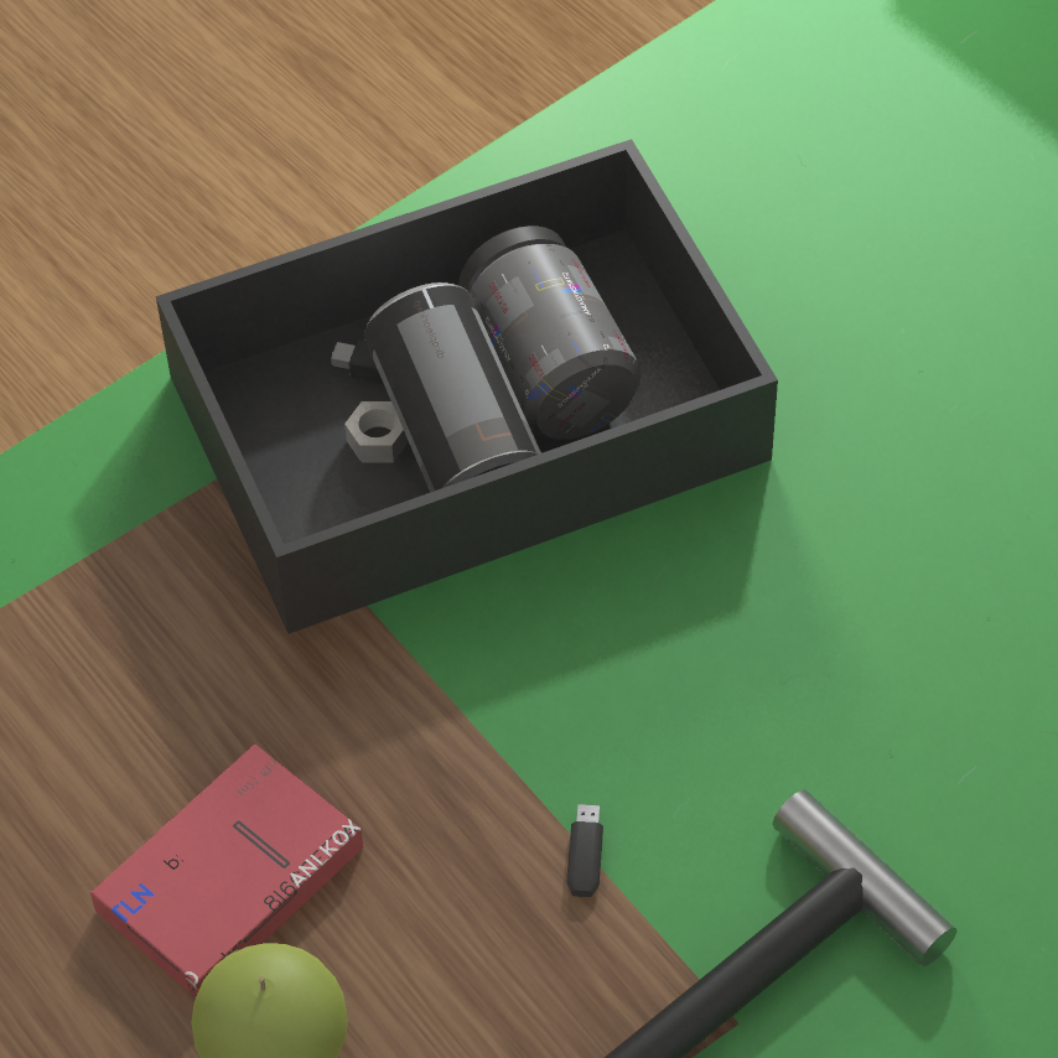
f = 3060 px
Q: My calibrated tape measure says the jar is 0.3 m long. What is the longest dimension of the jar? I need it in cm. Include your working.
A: Actual size ~ 30.0 cm (given)
No estimate is needed, so the answer is 30.0 cm.
